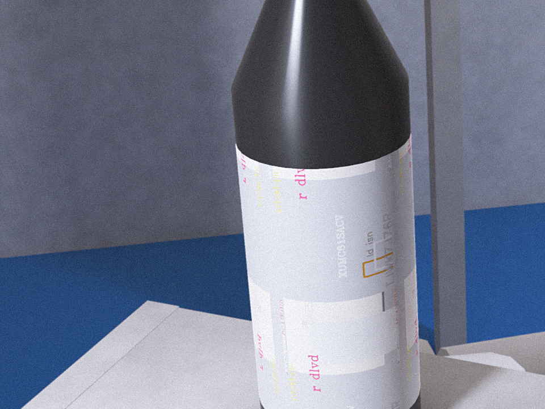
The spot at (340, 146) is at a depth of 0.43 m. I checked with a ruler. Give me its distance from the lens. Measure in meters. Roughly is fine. You said it's 0.43 m.
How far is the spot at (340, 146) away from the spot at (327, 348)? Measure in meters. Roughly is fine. I get 0.07 m.
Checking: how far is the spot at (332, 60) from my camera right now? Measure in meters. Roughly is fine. That's 0.43 m.
